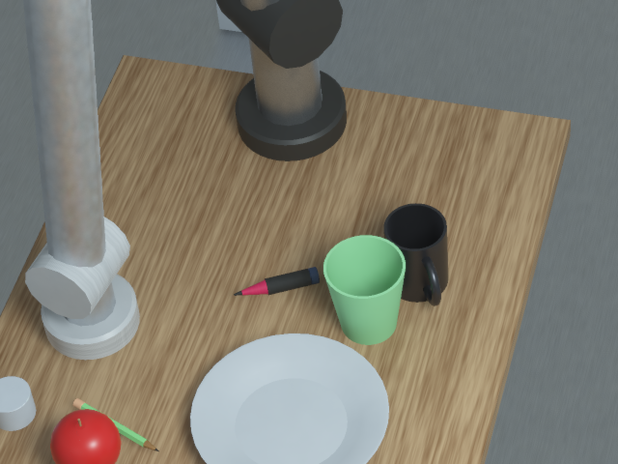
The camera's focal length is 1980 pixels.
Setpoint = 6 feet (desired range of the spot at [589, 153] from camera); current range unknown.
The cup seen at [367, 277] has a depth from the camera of 7 feet.
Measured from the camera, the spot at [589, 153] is 11 feet away.
